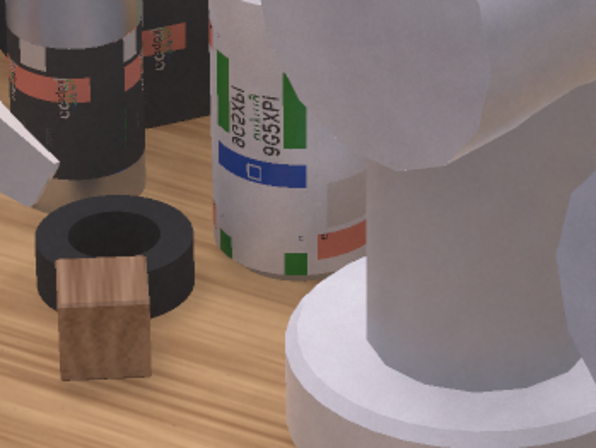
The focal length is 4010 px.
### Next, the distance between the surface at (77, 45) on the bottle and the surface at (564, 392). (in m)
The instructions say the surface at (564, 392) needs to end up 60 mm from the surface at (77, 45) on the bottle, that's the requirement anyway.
0.24 m

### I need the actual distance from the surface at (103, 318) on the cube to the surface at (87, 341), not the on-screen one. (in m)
0.01 m

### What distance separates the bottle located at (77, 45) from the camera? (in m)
1.4 m

